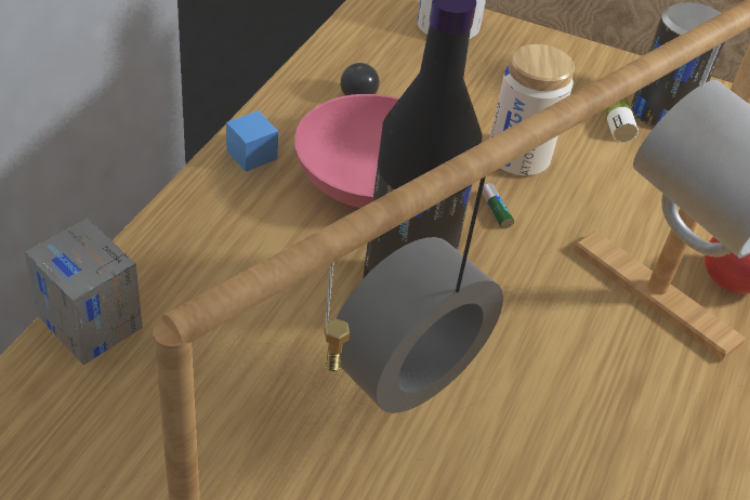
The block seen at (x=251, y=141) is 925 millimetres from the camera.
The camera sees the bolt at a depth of 505 millimetres.
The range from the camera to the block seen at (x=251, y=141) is 925 millimetres.
